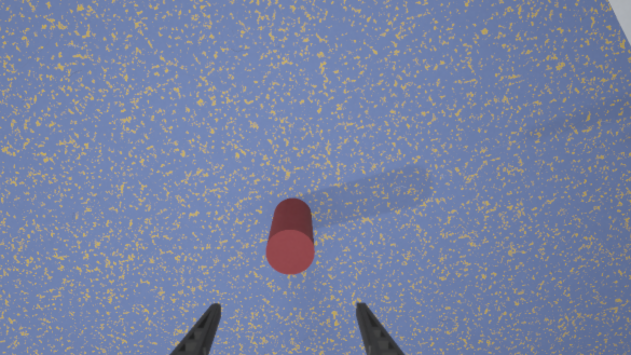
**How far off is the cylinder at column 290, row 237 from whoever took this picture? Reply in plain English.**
The depth is 24.8 cm.

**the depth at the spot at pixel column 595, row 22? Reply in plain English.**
About 29.6 cm from the camera.

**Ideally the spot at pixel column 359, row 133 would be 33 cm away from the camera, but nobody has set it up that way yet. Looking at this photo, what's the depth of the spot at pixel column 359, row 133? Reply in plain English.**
Depth: 31 cm.

